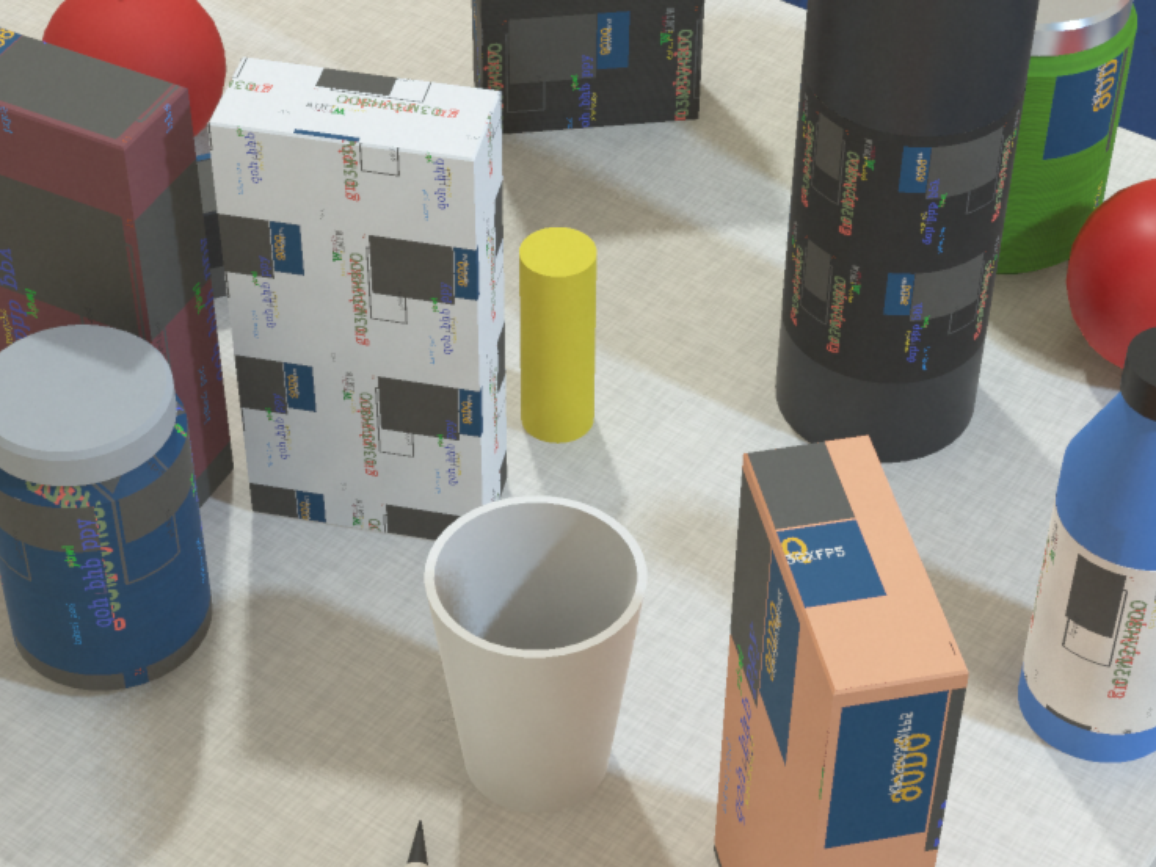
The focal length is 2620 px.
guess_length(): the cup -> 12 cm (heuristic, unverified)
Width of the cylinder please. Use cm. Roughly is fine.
roughly 3 cm
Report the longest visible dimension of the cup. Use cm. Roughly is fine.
roughly 10 cm
